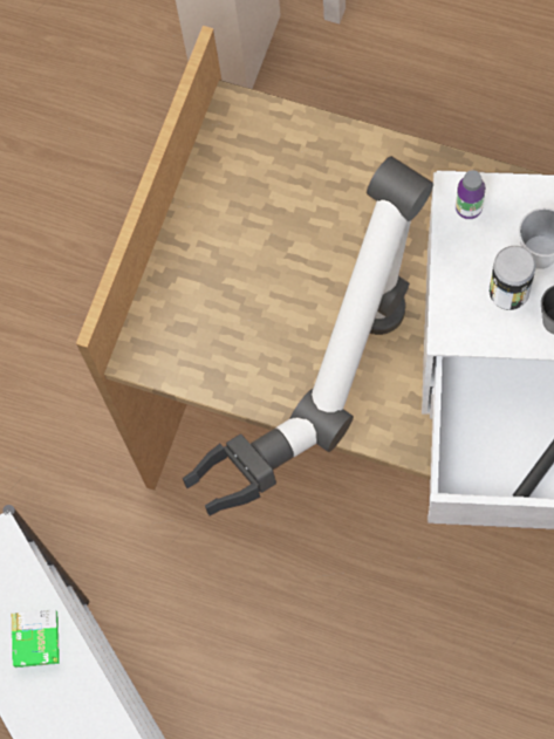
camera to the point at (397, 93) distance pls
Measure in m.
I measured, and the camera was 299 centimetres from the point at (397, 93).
2.99 m
